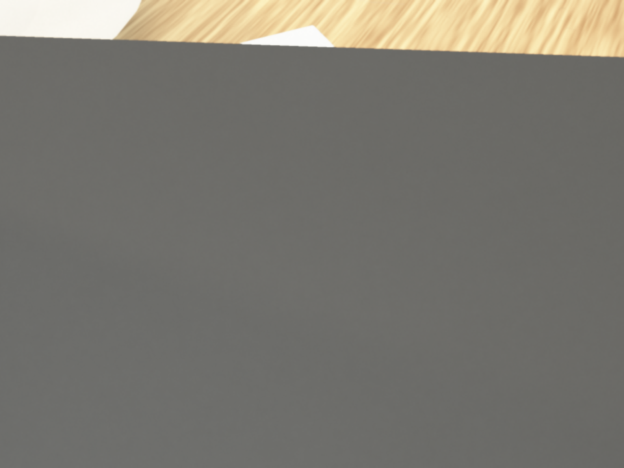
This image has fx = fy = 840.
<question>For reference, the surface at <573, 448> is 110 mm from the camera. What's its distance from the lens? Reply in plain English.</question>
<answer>The depth is 110 mm.</answer>
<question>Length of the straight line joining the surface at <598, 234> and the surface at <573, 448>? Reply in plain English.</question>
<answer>It comes to 43 mm.</answer>
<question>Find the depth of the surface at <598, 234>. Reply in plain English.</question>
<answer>139 mm from the camera.</answer>
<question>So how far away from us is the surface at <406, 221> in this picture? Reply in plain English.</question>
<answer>Depth: 139 mm.</answer>
